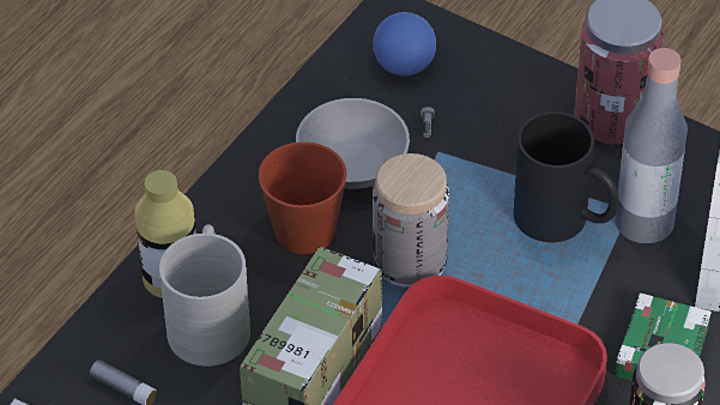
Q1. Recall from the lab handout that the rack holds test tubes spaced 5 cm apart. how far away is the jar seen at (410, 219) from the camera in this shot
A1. around 223 cm

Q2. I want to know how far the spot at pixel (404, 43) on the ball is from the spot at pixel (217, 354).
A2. around 41 cm

